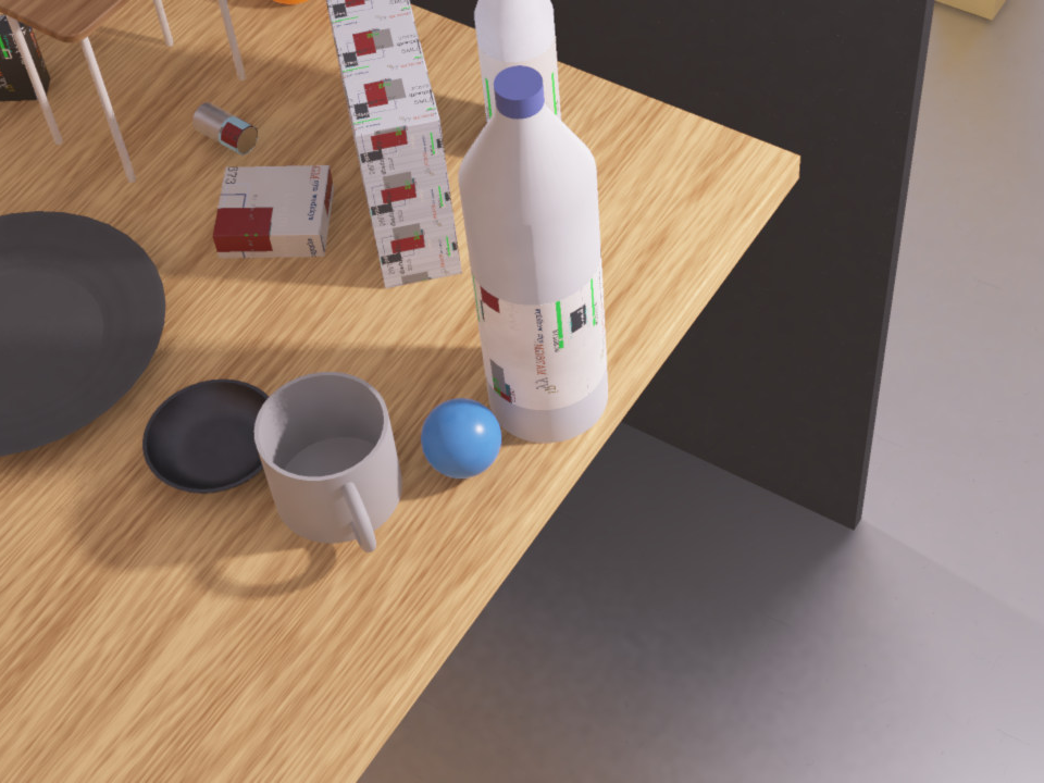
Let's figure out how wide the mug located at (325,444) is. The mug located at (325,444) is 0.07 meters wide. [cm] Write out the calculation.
True size = 7.0 cm (from the question)
No estimate is needed, so the answer is 7.0 cm.
